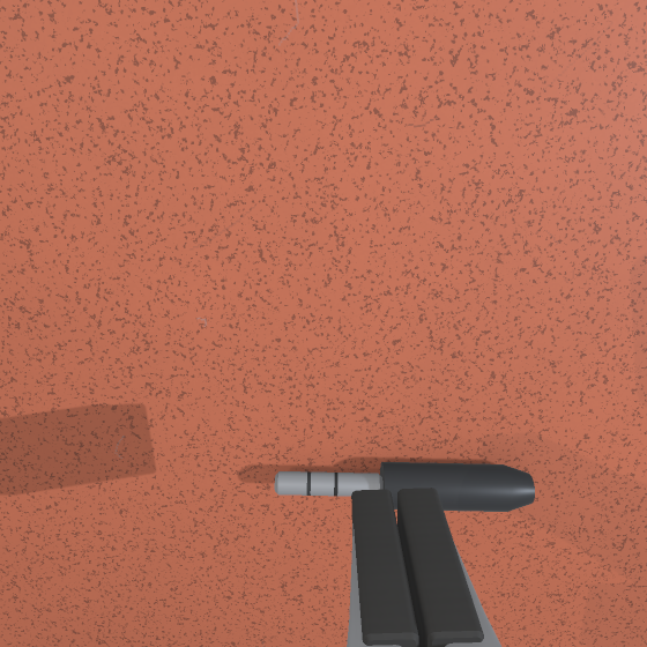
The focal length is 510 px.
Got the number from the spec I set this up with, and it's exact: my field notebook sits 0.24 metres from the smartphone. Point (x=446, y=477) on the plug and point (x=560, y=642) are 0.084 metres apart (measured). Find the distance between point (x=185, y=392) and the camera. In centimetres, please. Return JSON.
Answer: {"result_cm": 13.5}
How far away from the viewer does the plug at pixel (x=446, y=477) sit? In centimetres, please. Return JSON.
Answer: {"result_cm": 13.3}
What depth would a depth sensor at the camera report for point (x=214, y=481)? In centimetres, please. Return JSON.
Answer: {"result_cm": 14.5}
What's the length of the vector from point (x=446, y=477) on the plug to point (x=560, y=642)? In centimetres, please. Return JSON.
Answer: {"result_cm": 8.4}
